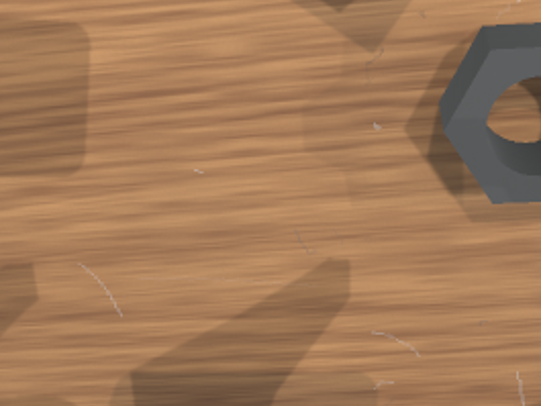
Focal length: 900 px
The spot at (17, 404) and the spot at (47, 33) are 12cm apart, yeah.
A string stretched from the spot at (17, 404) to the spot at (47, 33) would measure 12cm.
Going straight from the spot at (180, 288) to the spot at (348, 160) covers 6.3cm.
